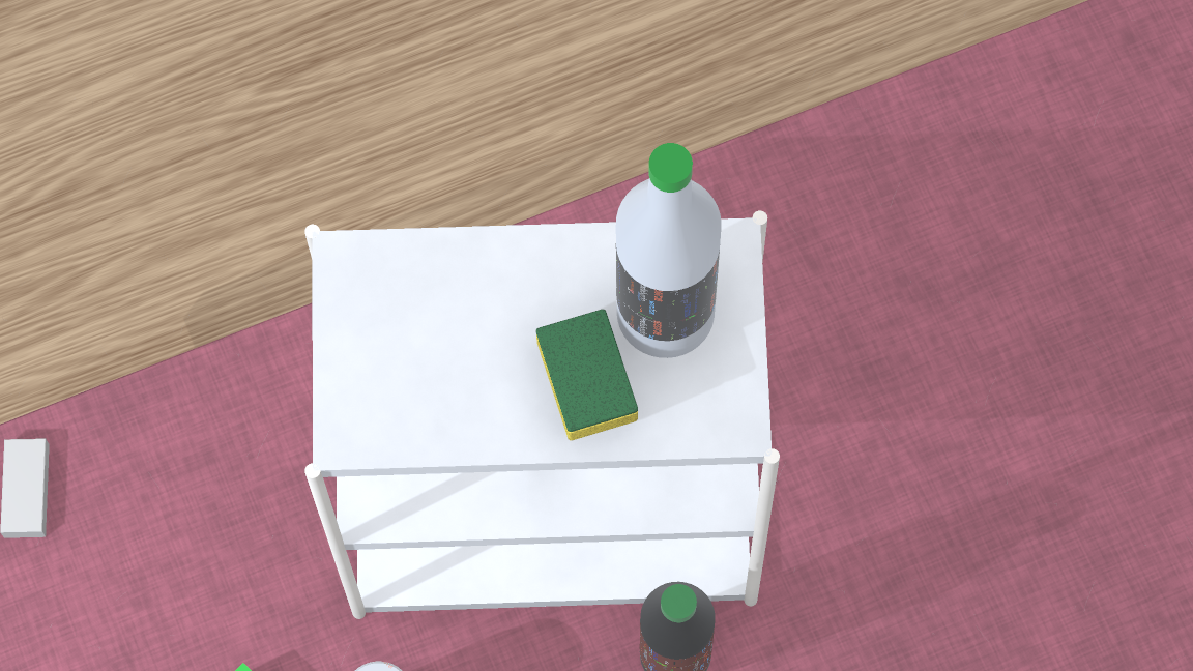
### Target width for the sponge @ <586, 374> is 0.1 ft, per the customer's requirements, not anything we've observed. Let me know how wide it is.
Roughly 0.2 ft.

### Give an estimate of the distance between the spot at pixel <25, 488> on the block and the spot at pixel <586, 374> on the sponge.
About 2.2 ft, straight-line.

